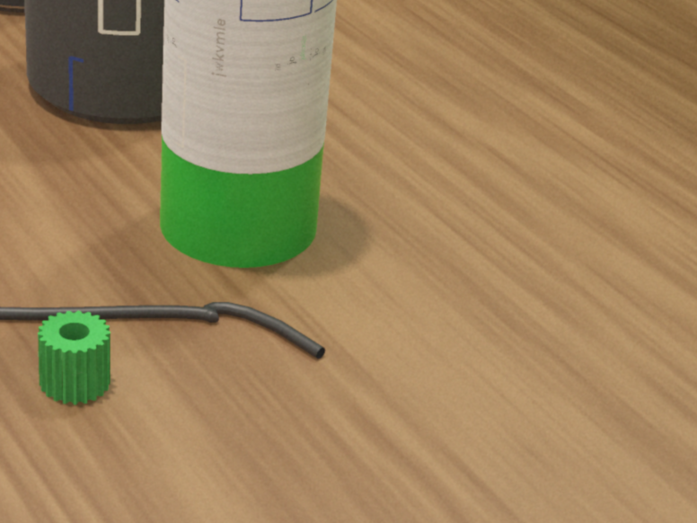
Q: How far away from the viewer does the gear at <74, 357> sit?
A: The gear at <74, 357> sits about 21.3 inches away.
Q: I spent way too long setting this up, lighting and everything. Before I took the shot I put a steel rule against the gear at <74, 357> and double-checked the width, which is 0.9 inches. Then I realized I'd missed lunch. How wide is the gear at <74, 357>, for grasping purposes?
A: The answer is 0.9 inches.
